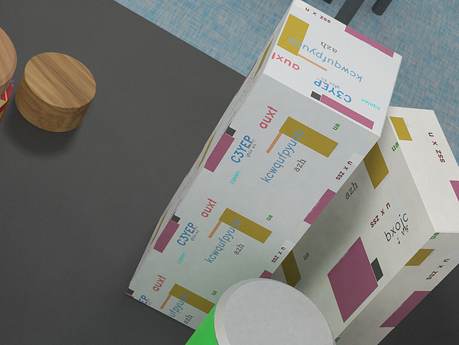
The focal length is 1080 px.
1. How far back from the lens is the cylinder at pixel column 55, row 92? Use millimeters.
about 745 mm
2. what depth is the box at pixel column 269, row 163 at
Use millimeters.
about 588 mm
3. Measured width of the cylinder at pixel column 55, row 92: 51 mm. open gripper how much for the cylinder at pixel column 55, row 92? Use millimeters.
51 mm
